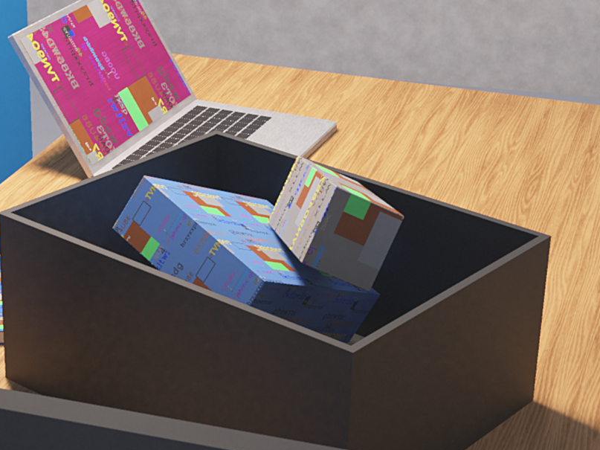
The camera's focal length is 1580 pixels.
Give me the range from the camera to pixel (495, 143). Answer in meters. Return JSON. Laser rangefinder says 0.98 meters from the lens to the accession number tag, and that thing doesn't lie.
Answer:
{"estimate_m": 2.13}
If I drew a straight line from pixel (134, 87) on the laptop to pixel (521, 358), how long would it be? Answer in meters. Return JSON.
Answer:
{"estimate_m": 0.83}
